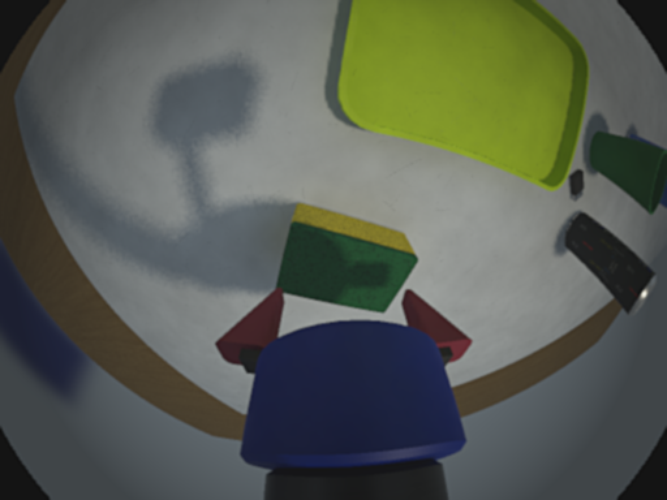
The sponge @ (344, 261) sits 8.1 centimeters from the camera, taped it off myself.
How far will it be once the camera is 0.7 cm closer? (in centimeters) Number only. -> 7.4
